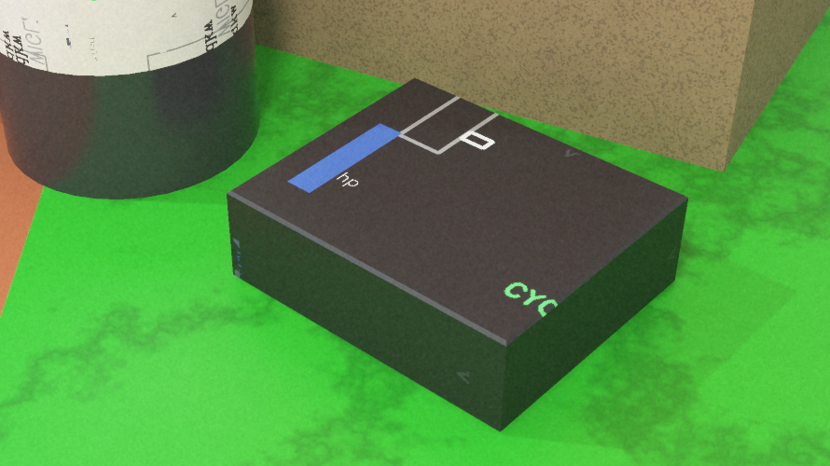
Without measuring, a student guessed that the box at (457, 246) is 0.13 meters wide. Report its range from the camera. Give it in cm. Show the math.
Real span ~ 9.1 cm
Endpoints: (305, 144), (618, 329)
Apparent span = sqrt((618 - 305)**2 + (329 - 144)**2) = 364 px
Focal length ~ 1430 px
Depth = focal length * real span / apparent span = 1430 * 9.1 / 364 = 35.8 cm
